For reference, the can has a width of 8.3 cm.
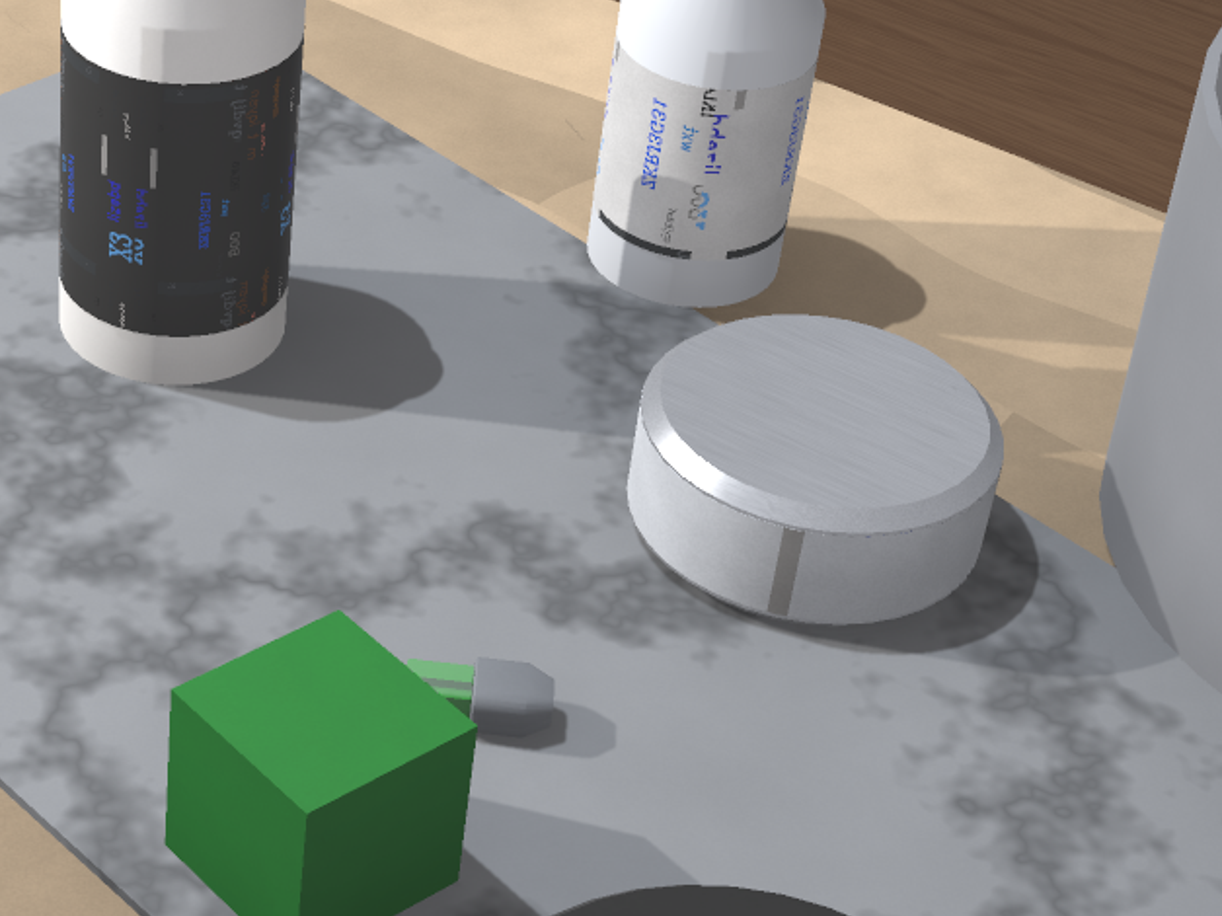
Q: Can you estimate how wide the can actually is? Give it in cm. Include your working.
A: Actual size ~ 8.3 cm (your figure)
Answer: 8.3 cm
